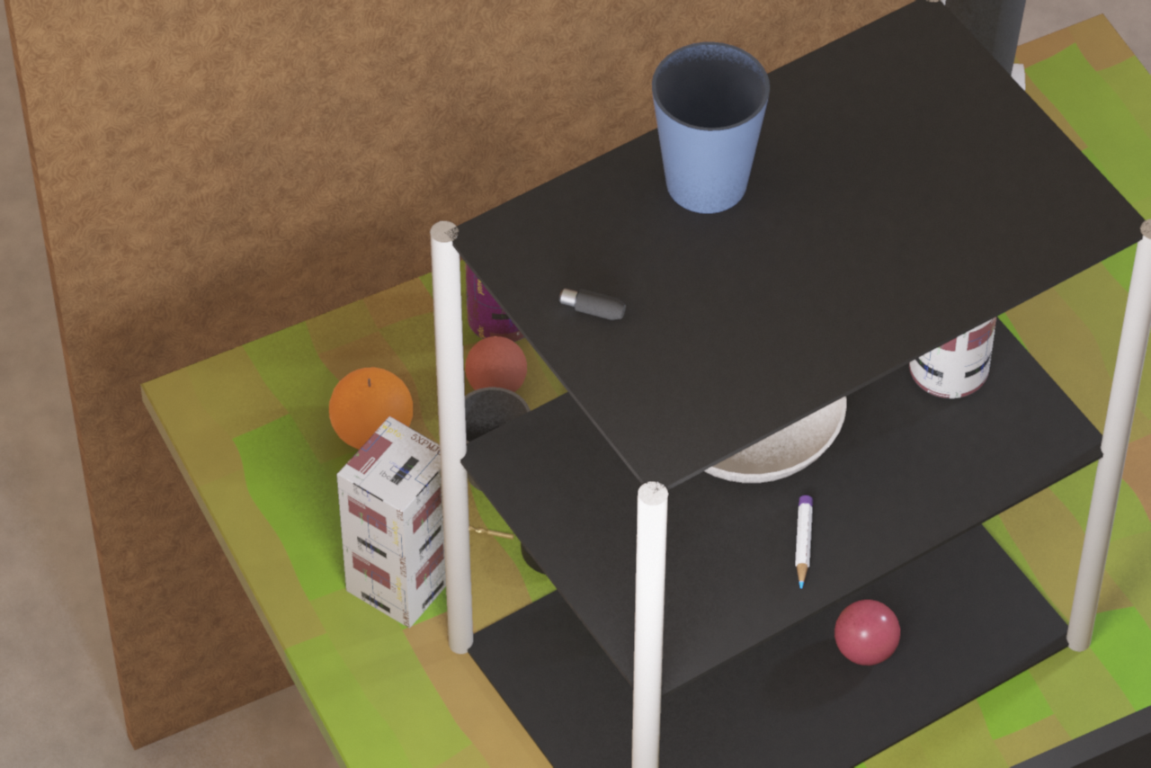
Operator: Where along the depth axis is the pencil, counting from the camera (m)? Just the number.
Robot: 3.23
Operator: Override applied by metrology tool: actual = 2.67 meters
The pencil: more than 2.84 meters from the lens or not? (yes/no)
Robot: No.
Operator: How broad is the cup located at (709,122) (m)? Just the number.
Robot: 0.06
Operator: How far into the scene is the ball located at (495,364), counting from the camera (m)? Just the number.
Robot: 3.01
